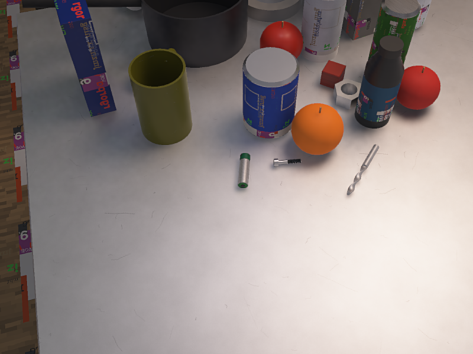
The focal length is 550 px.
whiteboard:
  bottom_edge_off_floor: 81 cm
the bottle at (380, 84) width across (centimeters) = 4.9
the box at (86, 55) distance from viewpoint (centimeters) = 72.5
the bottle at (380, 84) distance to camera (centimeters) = 72.4
